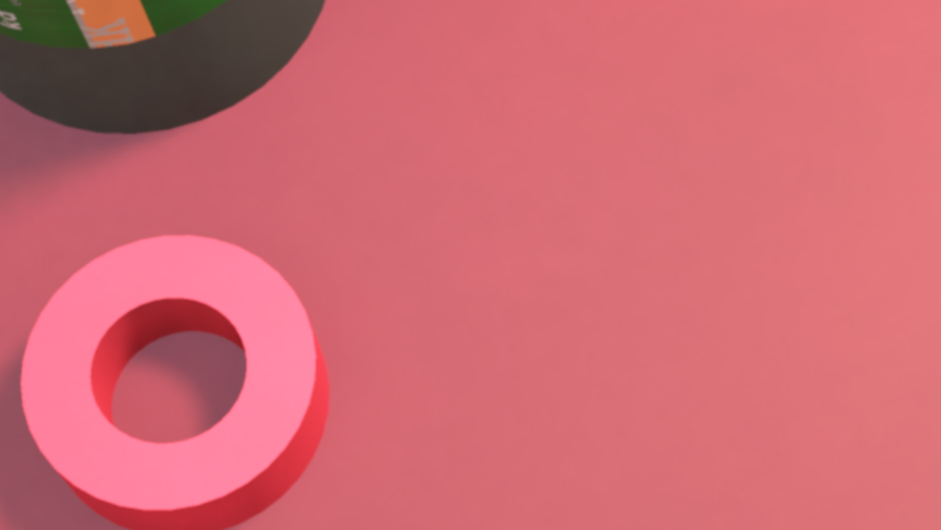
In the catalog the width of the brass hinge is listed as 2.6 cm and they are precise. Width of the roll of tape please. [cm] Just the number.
5.9
